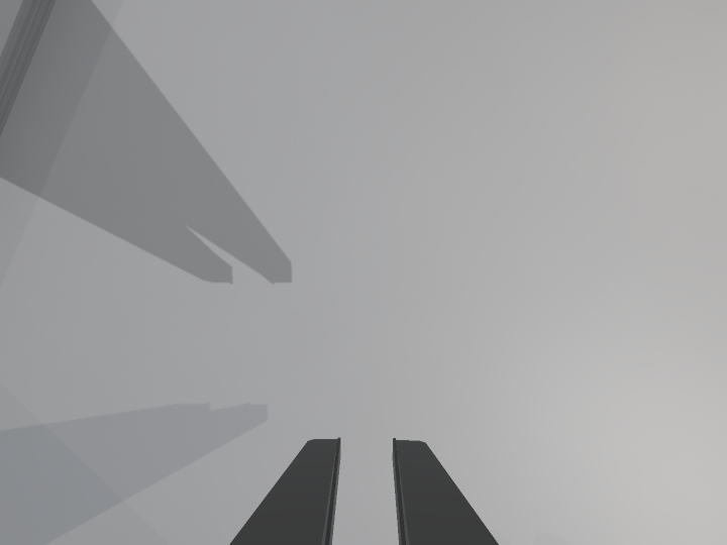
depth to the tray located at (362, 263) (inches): 5.7
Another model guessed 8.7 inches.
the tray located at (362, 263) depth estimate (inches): 5.7
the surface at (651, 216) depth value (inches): 5.7
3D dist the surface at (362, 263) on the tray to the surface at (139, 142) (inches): 2.6
